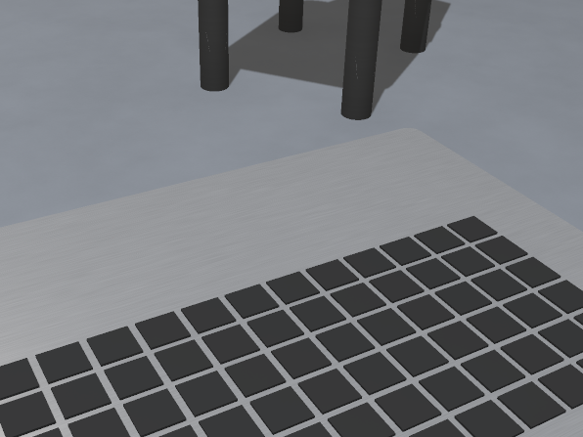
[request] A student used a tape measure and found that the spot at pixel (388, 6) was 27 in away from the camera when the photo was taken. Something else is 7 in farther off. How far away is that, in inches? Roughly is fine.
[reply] 34
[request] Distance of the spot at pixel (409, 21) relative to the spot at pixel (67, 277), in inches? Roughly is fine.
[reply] 14
